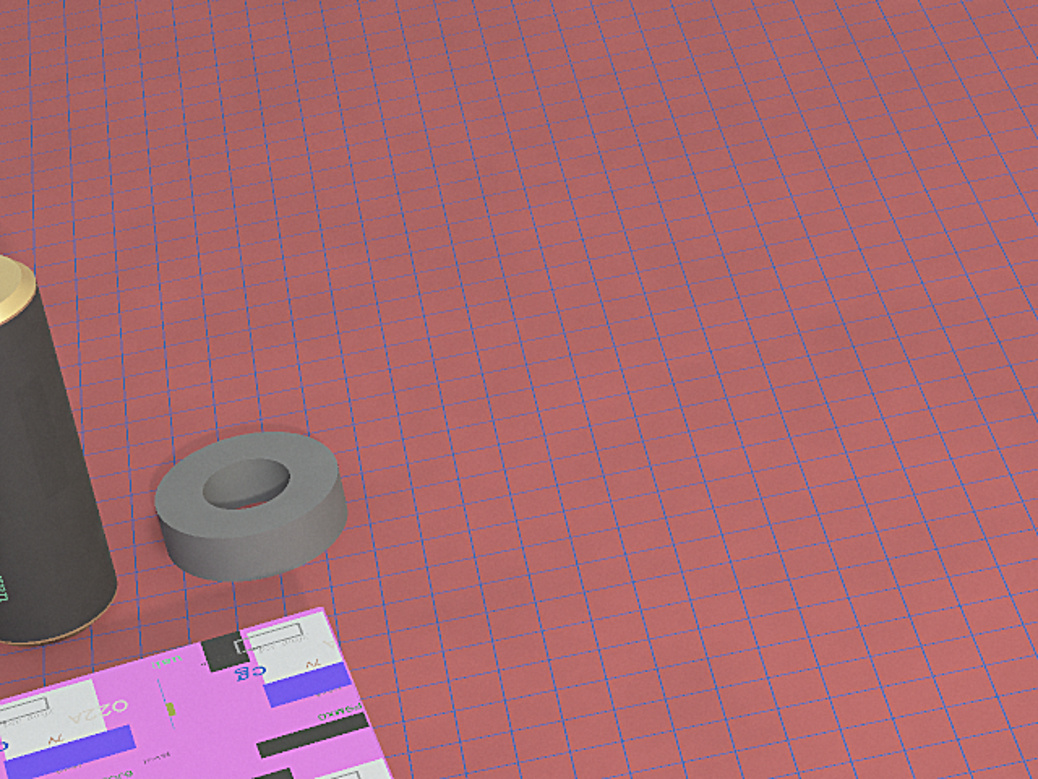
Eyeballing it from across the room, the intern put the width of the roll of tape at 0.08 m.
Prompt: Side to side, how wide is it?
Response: 0.07 m

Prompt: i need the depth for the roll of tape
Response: 1.25 m

